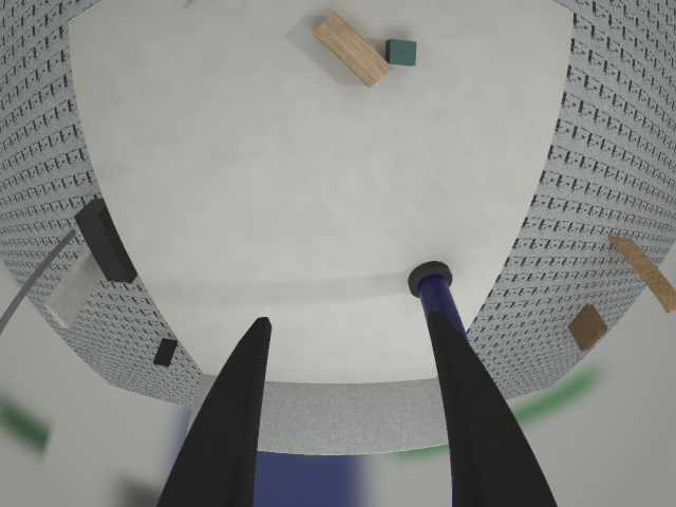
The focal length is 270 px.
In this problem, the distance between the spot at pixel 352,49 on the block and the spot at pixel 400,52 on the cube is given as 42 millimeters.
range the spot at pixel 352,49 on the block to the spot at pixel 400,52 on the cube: 42 millimeters
